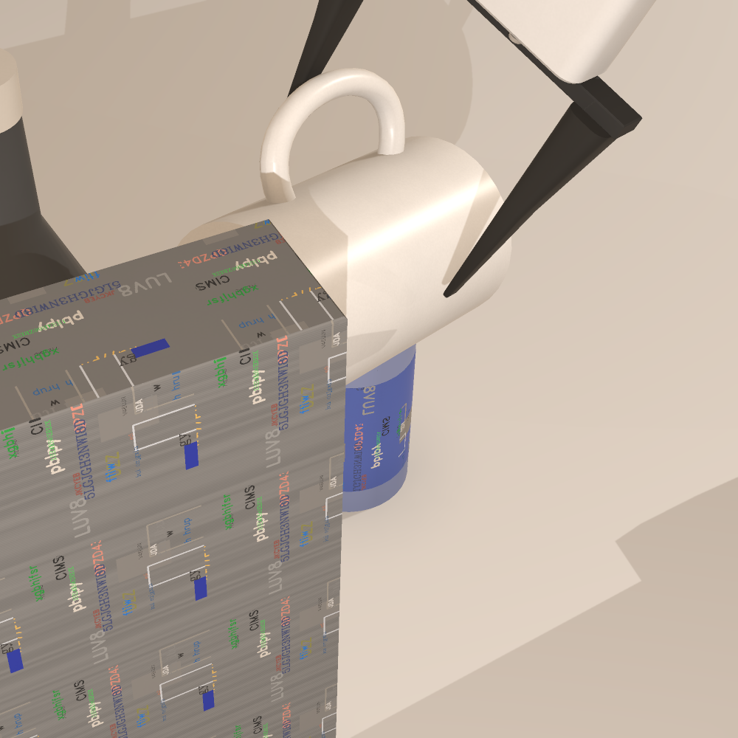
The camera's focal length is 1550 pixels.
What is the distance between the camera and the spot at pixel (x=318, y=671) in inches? ~21.5 inches
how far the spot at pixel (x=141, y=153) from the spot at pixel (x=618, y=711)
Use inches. ~19.1 inches
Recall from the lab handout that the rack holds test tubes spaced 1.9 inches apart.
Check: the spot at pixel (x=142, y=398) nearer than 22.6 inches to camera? yes
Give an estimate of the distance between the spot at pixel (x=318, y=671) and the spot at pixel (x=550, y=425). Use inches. ~12 inches
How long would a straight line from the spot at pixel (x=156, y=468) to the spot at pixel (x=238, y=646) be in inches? ~3.9 inches
